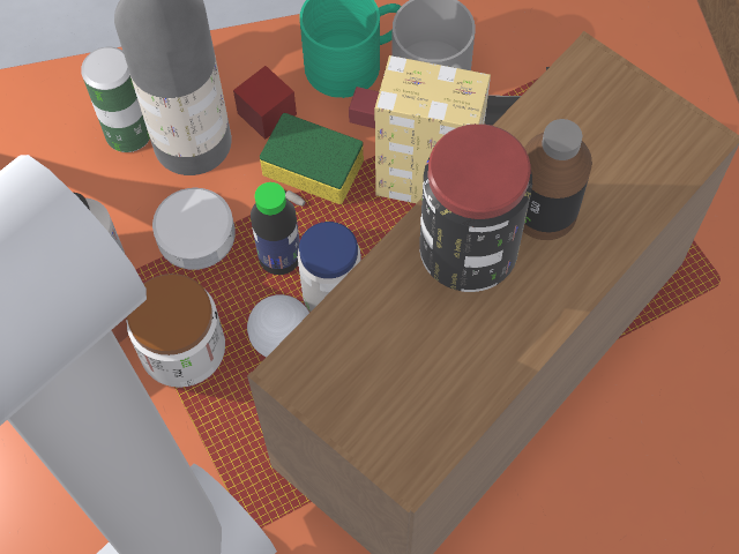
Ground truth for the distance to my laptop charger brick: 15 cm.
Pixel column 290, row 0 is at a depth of 186 cm.
